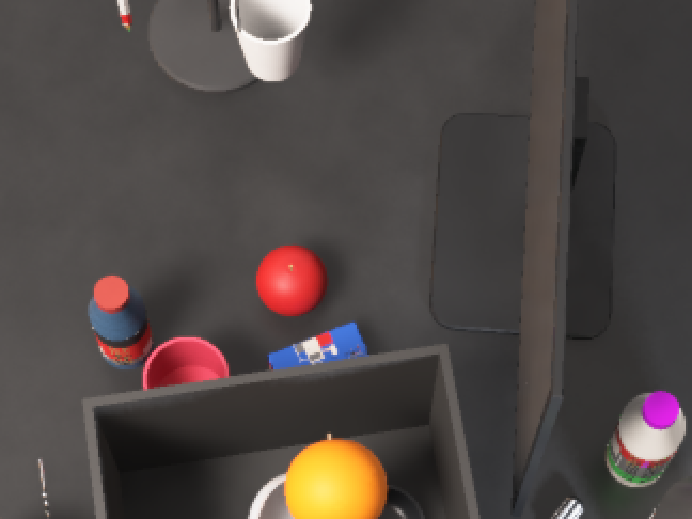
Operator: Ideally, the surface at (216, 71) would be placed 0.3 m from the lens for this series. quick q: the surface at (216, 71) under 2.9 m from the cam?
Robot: Yes.
